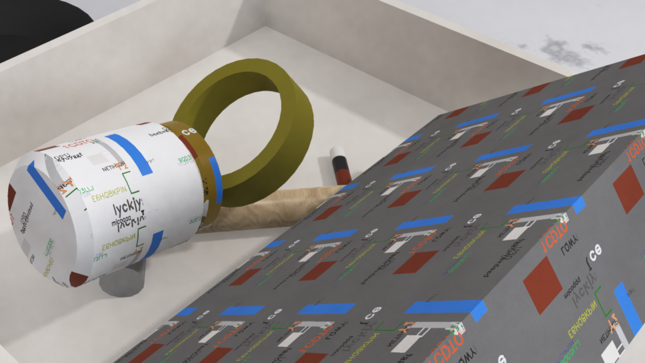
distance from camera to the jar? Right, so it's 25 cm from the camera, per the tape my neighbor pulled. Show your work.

Depth = 25.0 cm (given)
No estimate is needed, so the answer is 25.0 cm.
